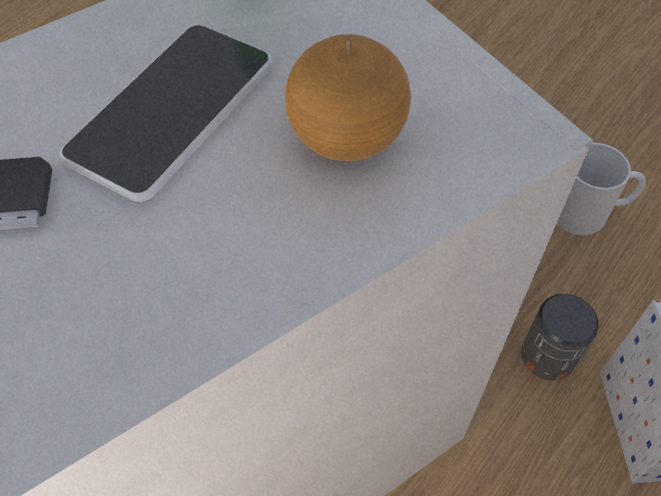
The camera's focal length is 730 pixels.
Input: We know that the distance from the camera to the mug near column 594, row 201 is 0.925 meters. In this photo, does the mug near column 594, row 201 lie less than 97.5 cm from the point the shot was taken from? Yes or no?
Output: yes
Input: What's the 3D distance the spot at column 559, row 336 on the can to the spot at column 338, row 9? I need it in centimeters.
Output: 46.8
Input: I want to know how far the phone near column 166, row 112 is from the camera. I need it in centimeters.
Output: 42.7
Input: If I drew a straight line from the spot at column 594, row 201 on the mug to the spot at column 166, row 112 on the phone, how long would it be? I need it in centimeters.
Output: 66
